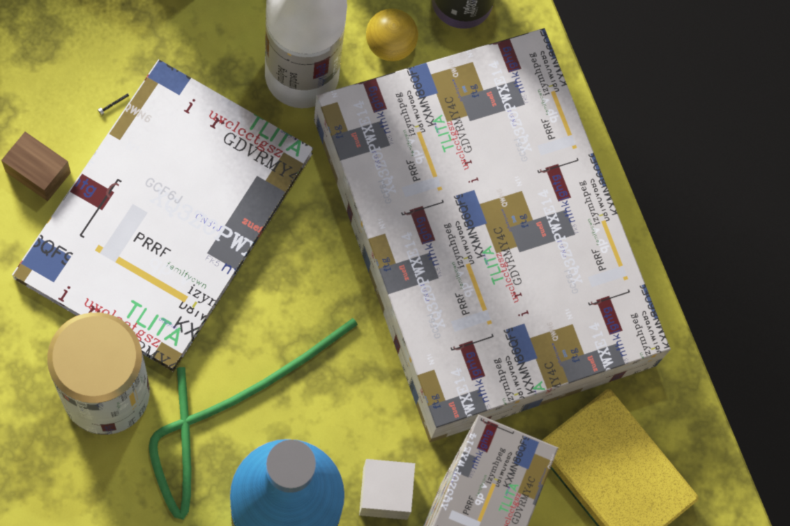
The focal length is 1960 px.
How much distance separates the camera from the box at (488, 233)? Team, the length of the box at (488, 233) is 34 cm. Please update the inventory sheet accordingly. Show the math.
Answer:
Actual size ≈ 34.0 cm (as stated)
Opposite edges: (430, 61), (551, 401)
Apparent size = √((551 - 430)² + (401 - 61)²) = 361 px
Depth = focal length × actual size / apparent size = 1960 × 34.0 / 361 = 184.6 cm
